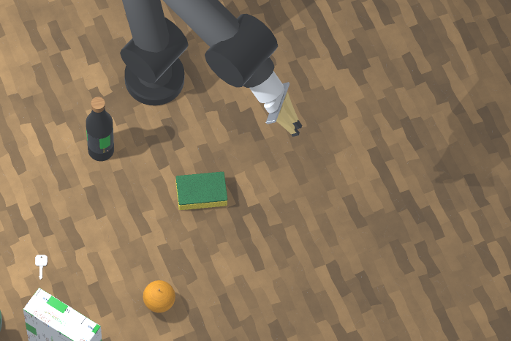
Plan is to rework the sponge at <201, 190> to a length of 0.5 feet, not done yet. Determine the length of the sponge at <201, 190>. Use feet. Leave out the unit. 0.4
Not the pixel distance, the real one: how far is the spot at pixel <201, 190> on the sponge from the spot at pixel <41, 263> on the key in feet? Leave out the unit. 1.3
